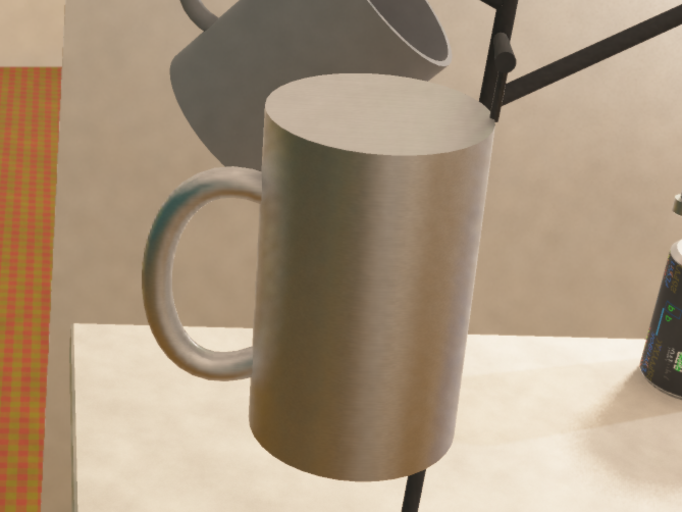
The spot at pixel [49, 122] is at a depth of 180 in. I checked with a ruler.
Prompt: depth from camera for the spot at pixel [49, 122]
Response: 180 in

